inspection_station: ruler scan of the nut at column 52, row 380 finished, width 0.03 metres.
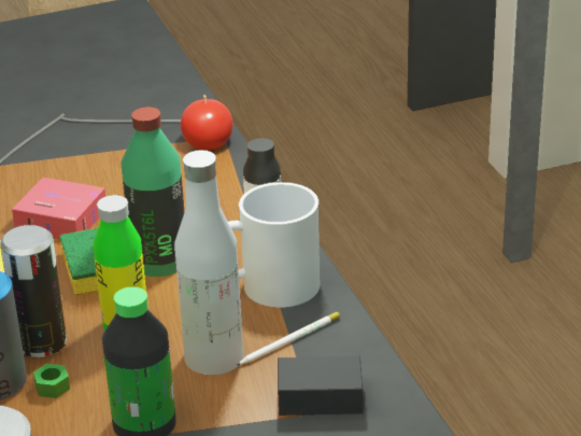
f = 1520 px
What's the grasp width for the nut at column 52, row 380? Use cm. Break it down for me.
Physical size ~ 3.0 cm (your figure)
No estimate is needed, so the answer is 3.0 cm.
